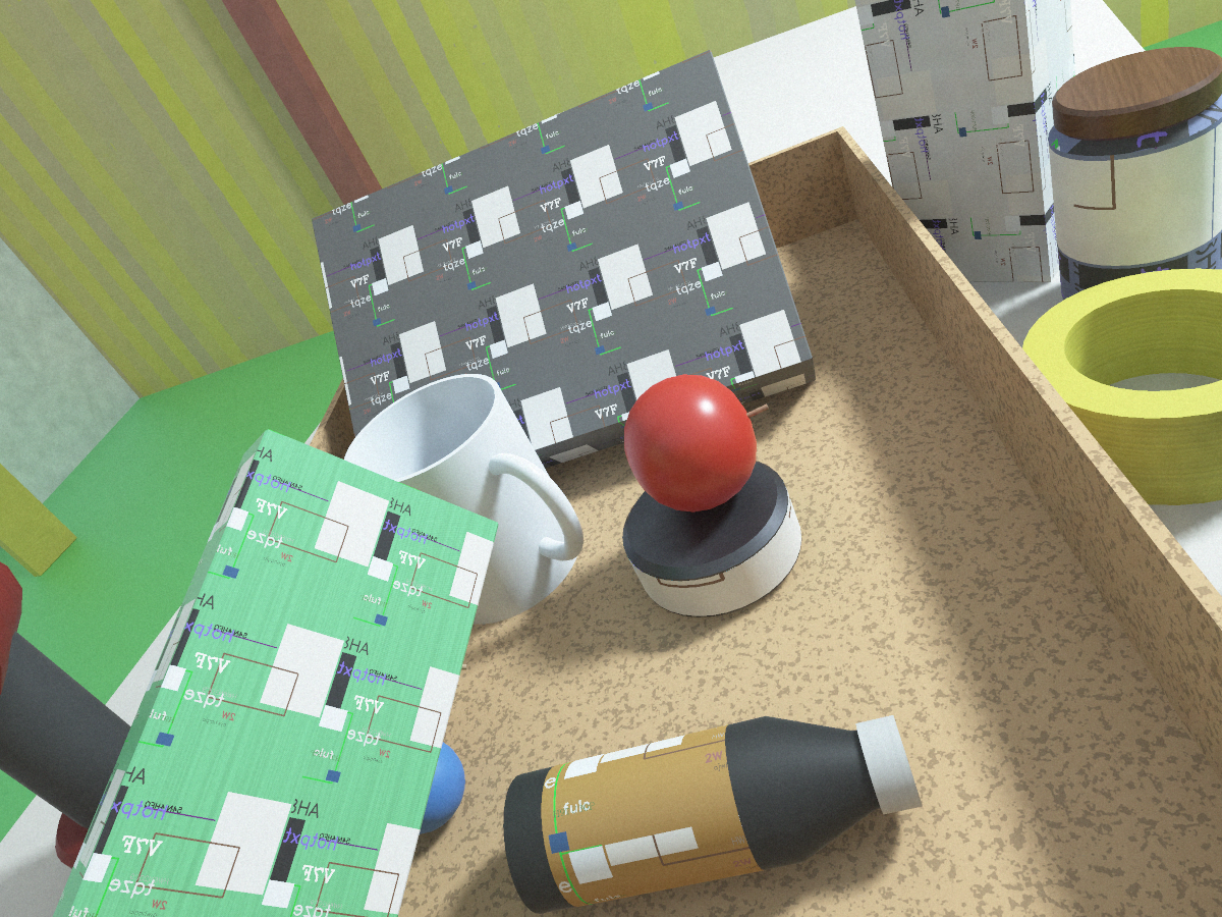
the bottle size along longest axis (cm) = 14
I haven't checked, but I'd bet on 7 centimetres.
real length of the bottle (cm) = 14
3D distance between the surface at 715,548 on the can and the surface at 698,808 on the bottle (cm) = 13
